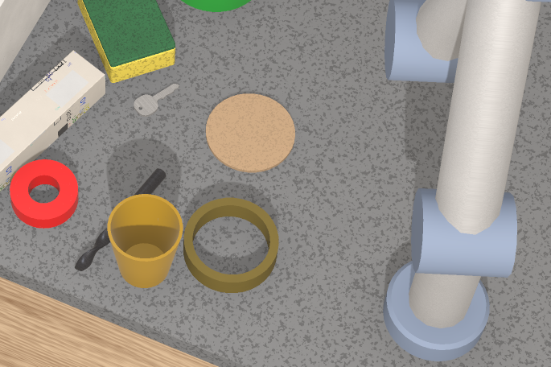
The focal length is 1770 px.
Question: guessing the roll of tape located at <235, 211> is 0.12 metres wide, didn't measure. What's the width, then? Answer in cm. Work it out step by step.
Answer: Depth ≈ 173.2 cm
Edge pixels: (183, 245), (277, 245)
Span in pixels = 277 − 183 = 94 px
Real span = depth × span in pixels / focal length = 173.2 × 94 / 1770 = 9.2 cm
